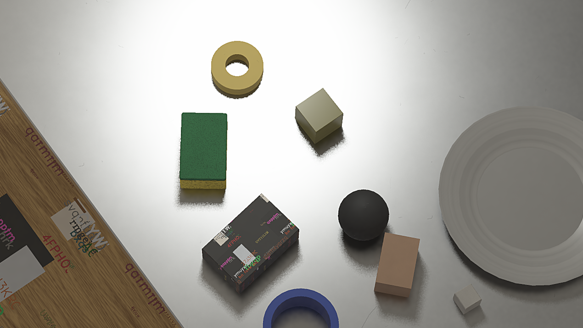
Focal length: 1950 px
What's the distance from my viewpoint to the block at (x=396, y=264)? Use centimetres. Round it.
The block at (x=396, y=264) sits about 250 centimetres away.
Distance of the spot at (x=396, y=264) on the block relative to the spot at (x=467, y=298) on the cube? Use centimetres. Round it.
~10 centimetres
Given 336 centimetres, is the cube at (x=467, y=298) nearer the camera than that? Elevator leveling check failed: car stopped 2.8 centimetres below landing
Yes
